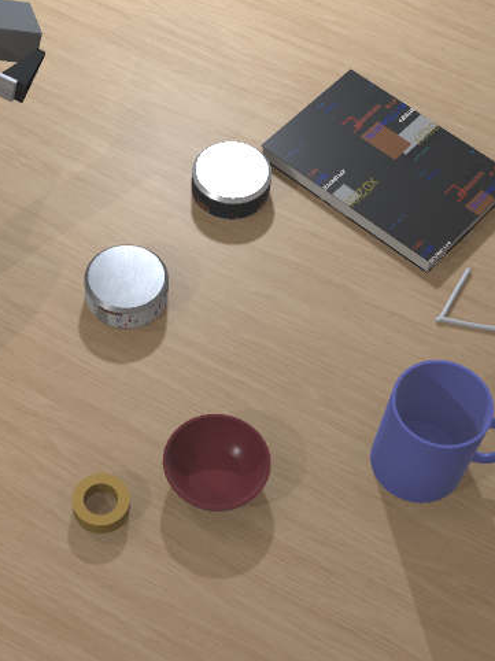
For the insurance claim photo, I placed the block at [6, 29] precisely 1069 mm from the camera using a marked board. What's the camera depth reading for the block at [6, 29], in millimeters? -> 1069
